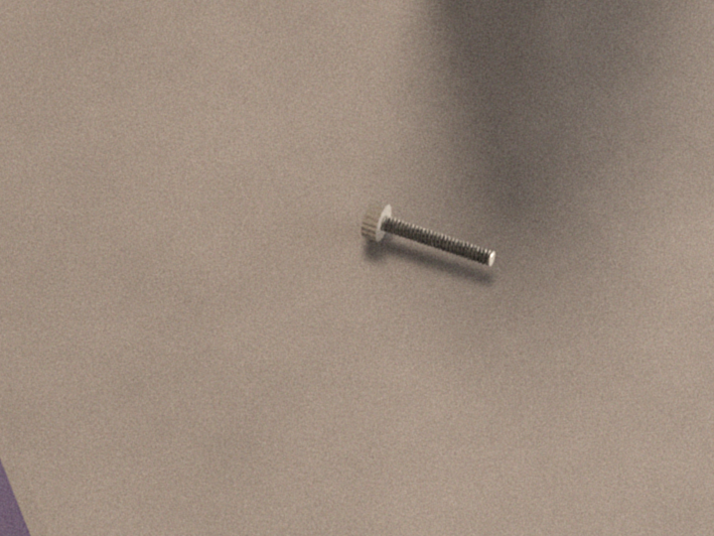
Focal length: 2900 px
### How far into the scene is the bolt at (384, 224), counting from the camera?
Maybe 27.7in.

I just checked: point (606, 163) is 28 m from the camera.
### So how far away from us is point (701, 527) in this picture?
Approximately 25.8in.

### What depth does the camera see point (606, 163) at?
I think there's been a mix-up: it looks like 28.3in, not 28 m.

